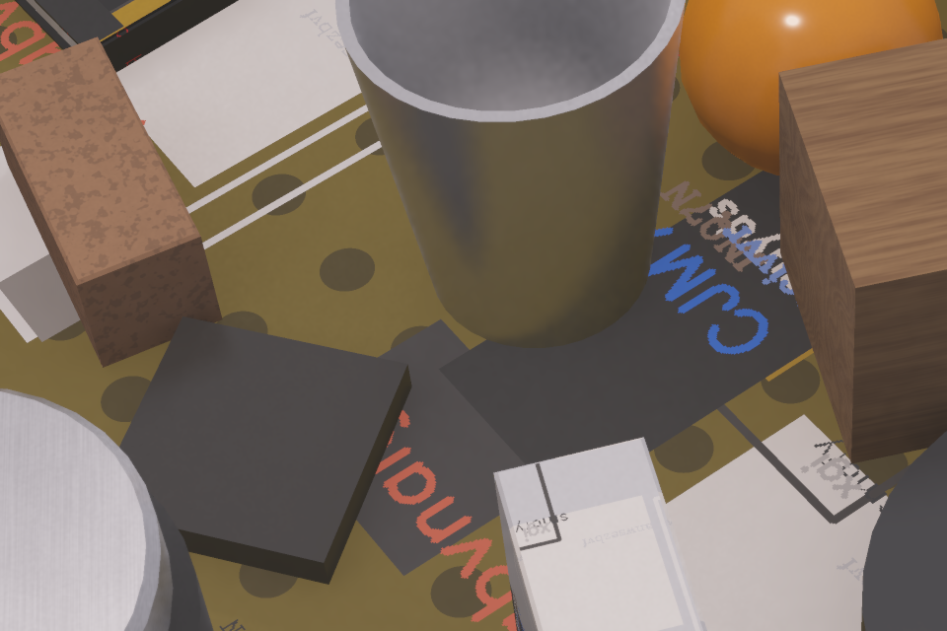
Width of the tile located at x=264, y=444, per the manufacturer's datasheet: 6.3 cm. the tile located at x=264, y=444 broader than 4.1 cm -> yes
